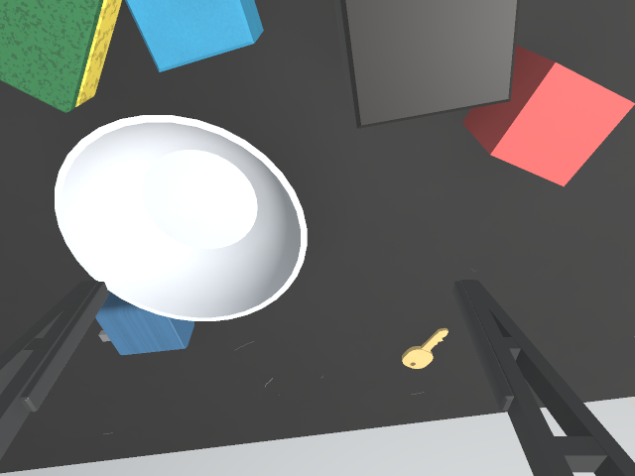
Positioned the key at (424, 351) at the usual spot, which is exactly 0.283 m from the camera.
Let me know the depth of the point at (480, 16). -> roughly 0.103 m
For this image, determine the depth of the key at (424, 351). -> 0.283 m
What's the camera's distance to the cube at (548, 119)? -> roughly 0.153 m
